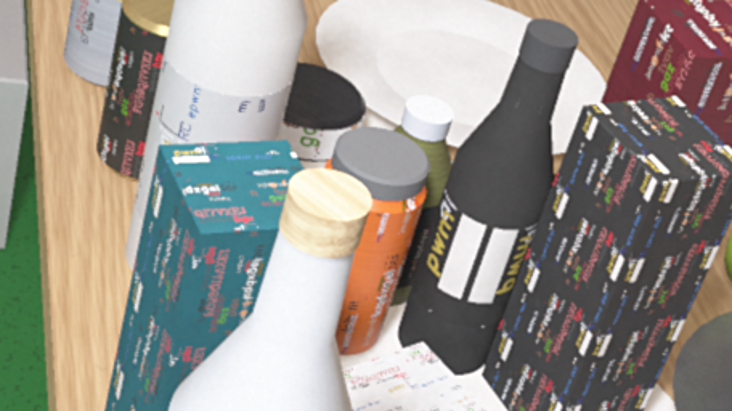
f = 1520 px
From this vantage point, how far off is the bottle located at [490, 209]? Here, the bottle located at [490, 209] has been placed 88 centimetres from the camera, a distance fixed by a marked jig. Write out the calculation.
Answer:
Depth = 88.0 cm, as given
So the depth is 88.0 cm.
